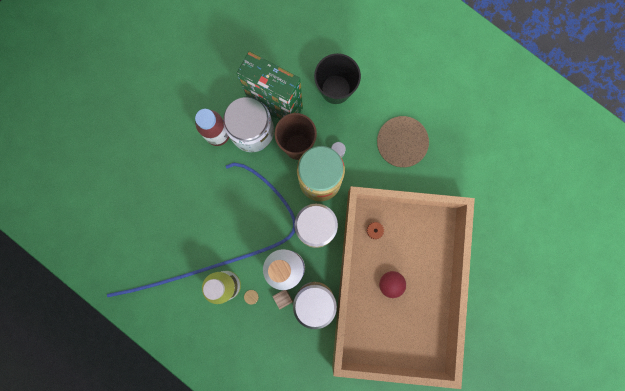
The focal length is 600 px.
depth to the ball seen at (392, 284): 0.97m
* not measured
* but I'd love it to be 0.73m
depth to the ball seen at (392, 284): 0.97m
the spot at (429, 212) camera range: 1.03m
